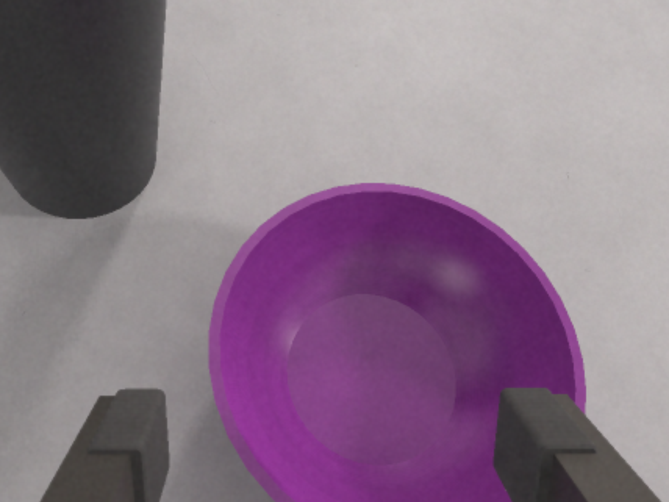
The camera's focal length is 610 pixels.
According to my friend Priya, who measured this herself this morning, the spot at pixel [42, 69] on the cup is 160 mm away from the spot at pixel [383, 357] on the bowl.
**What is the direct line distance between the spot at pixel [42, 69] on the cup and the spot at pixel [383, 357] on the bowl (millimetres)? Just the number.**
160

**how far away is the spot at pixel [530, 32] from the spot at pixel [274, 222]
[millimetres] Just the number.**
217

